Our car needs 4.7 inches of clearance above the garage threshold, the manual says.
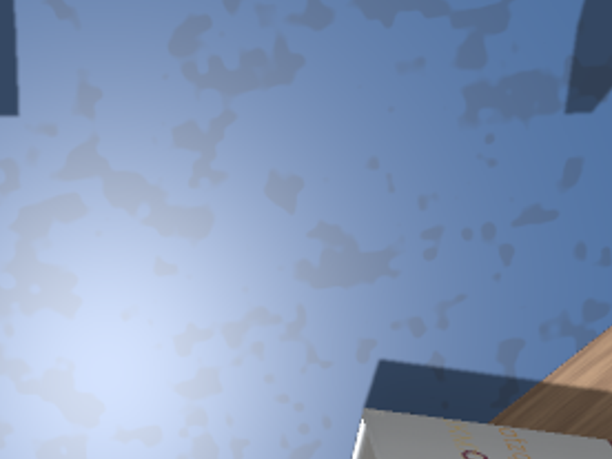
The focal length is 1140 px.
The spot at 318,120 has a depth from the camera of 9.2 inches.
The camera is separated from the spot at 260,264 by 9.6 inches.
